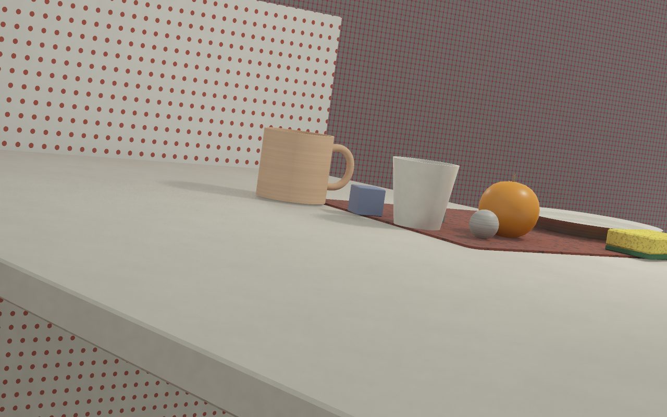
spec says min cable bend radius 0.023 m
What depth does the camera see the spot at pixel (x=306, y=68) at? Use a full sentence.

The spot at pixel (x=306, y=68) is at a depth of 1.975 m.

